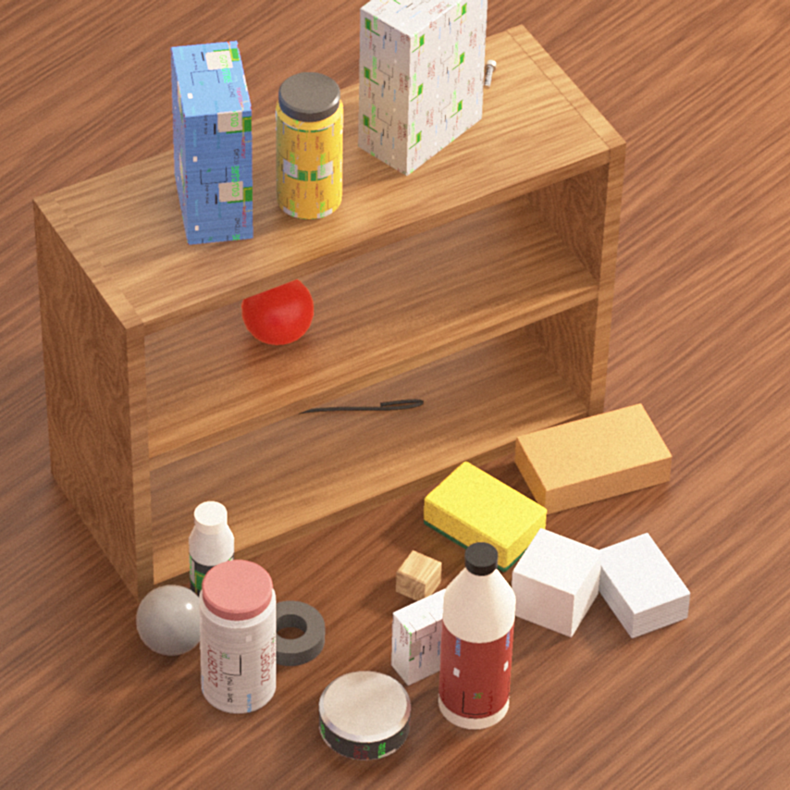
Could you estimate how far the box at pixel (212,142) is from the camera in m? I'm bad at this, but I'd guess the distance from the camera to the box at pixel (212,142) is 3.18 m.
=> About 3.37 m
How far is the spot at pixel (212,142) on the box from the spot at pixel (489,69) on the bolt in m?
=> About 0.36 m
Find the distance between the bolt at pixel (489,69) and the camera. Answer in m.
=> About 3.62 m
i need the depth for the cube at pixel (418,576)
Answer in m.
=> About 3.64 m
